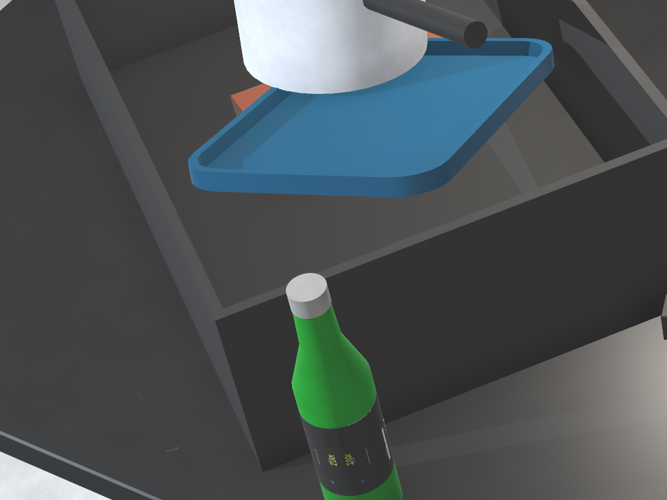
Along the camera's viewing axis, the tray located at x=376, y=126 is 1.93 m out.
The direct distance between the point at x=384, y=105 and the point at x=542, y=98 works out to 0.22 m.
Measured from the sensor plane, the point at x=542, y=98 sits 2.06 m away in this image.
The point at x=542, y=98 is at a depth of 2.06 m.
